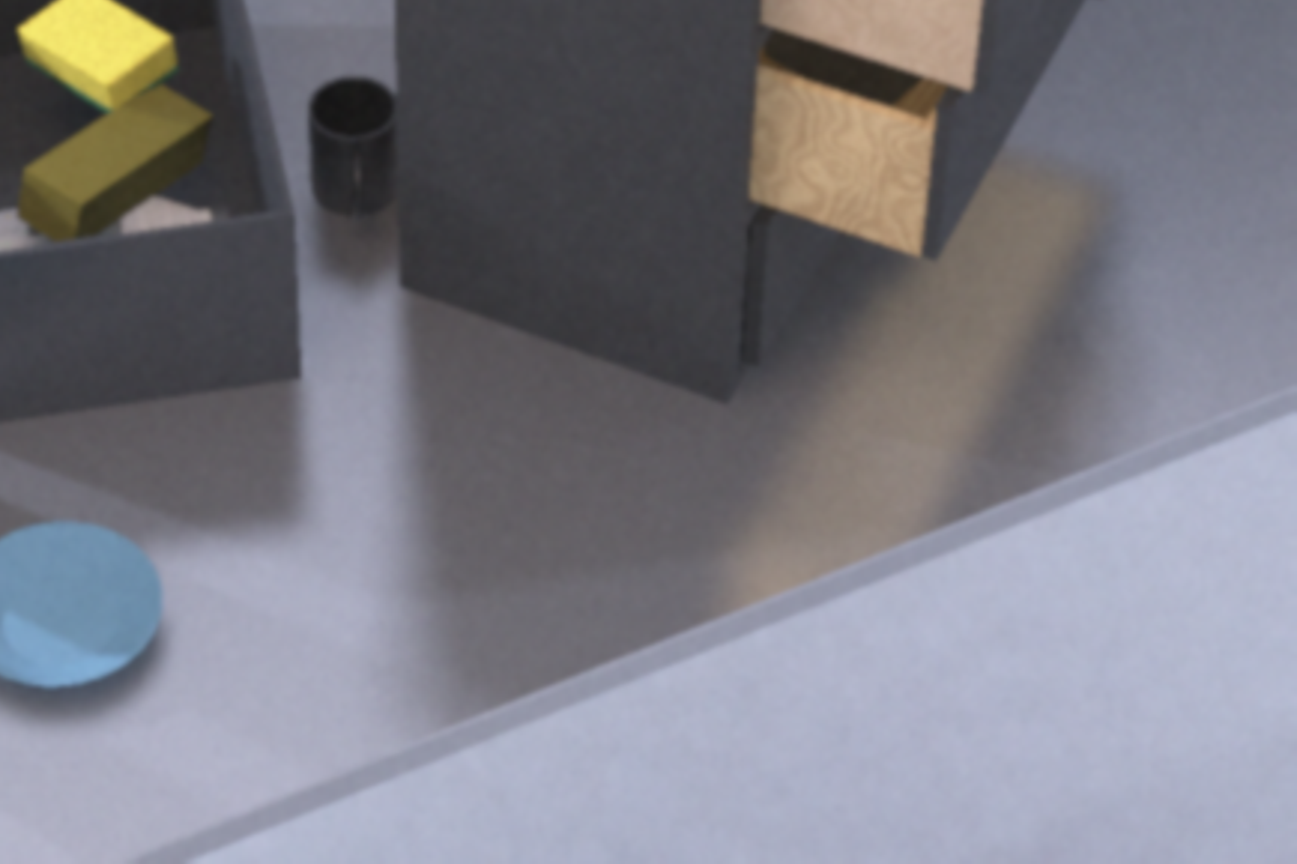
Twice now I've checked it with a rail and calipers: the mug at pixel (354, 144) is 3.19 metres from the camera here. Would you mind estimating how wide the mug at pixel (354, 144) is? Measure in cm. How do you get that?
Depth = 319.0 cm (as stated)
Opposite edges: (309, 147), (395, 147)
Size in the image = 395 - 309 = 86 px
Focal length: about 4310 px
Actual size = depth * size in the image / focal length = 319.0 * 86 / 4310 = 6.4 cm
